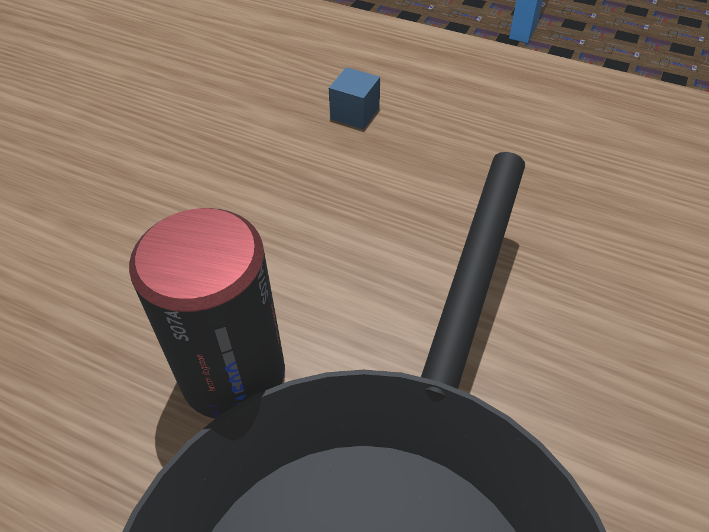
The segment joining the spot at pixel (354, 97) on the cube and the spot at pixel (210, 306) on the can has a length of 295 mm.
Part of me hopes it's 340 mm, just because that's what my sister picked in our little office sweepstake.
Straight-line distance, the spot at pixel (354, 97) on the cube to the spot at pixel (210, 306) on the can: 295 mm.
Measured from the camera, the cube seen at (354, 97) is 546 mm away.
